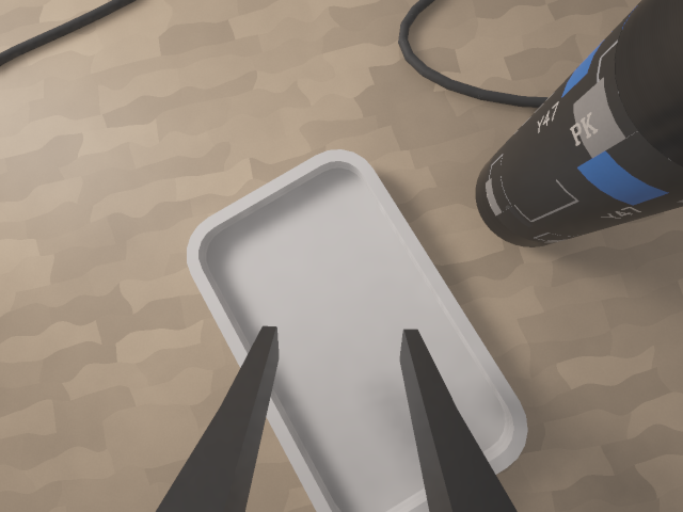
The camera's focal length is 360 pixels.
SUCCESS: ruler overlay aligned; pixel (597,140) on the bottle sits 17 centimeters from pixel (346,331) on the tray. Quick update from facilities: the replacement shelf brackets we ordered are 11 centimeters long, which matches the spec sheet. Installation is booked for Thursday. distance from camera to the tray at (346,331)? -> The depth is 24 centimeters.
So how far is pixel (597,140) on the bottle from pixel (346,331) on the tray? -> 17 centimeters
